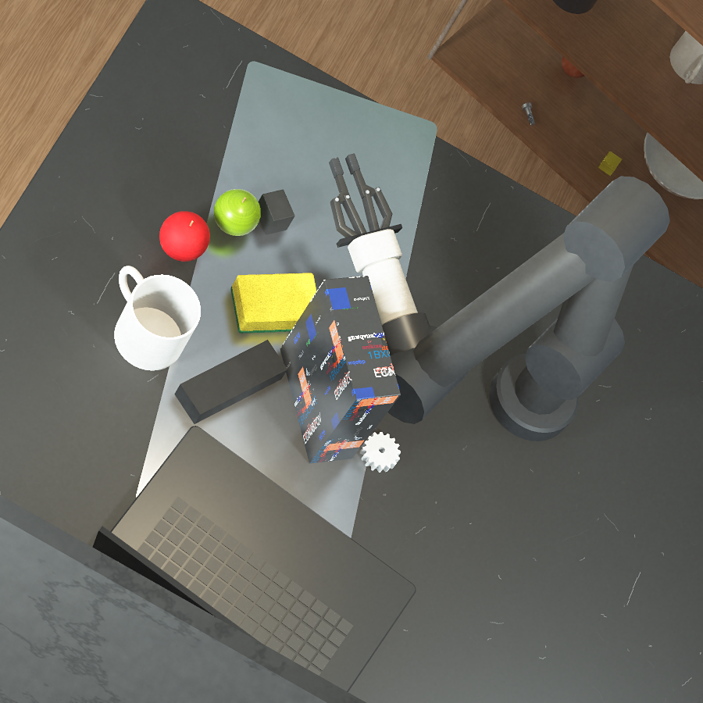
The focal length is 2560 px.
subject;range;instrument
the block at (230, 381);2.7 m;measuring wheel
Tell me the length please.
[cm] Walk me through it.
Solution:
Distance from the camera = 270.0 cm (given)
Edge pixels: (182, 406), (278, 357)
Size in pixels = sqrt((278 - 182)^2 + (406 - 357)^2) = 108 px
Physical size = distance from the camera * size in pixels / focal length = 270.0 * 108 / 2560 = 11.4 cm
